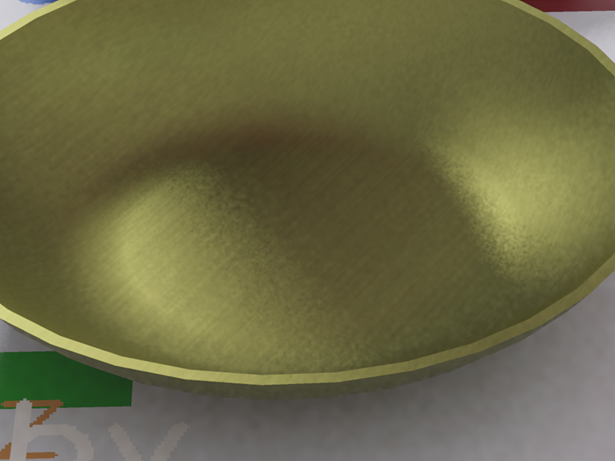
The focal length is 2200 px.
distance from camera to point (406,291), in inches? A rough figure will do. 20 inches
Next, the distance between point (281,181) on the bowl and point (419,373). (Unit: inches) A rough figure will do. 4 inches
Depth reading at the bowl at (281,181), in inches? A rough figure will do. 21 inches
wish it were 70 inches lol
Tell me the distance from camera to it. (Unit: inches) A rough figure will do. 21 inches
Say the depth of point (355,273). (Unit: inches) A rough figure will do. 20 inches
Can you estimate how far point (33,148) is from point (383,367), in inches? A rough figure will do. 5 inches
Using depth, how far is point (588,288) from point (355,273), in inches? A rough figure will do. 3 inches
